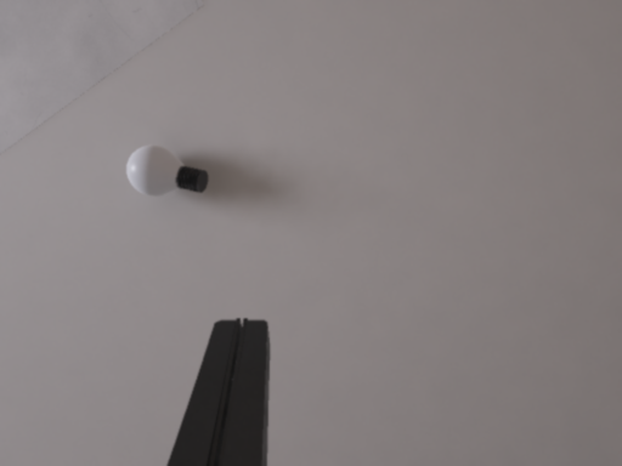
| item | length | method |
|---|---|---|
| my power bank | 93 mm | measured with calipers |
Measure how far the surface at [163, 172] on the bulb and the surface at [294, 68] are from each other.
83 mm
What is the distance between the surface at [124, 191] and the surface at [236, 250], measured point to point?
73 mm
